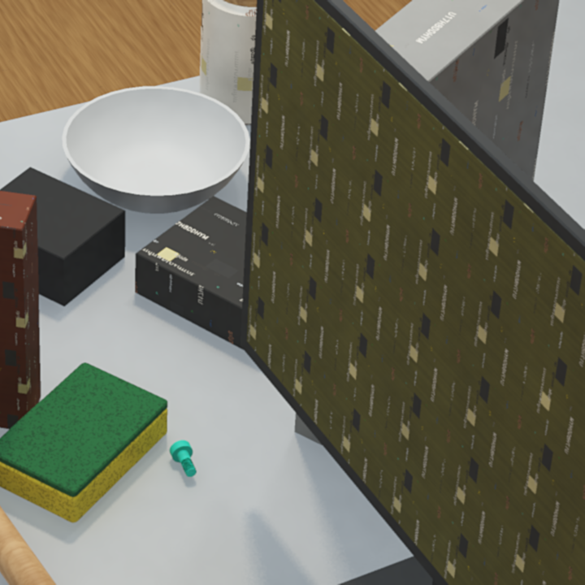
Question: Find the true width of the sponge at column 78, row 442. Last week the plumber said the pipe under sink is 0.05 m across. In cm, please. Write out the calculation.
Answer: Depth ≈ 161.7 cm
Edge pixels: (40, 402), (117, 480)
Size in the image = √((117 − 40)² + (480 − 402)²) = 110 px
Focal length ≈ 2360 px
True size = depth × size in the image ÷ focal length = 161.7 × 110 ÷ 2360 = 7.5 cm
